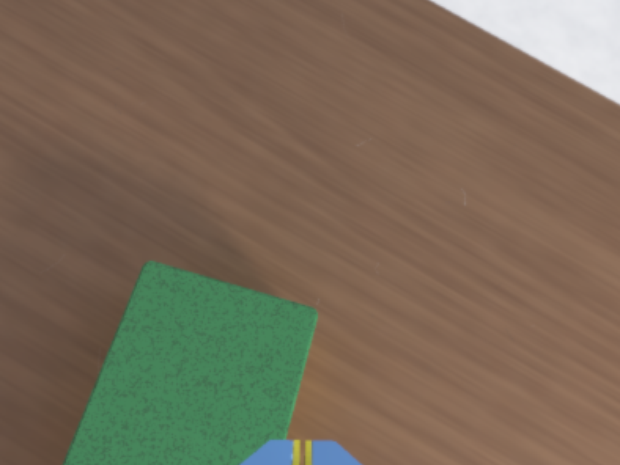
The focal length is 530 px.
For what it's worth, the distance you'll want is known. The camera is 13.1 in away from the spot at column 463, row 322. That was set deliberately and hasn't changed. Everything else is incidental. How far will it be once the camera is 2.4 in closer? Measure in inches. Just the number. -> 10.7
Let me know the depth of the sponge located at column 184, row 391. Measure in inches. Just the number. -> 9.6
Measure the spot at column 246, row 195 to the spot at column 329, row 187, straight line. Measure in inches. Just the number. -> 2.2
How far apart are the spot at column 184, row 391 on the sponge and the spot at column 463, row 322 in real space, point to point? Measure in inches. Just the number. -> 7.1
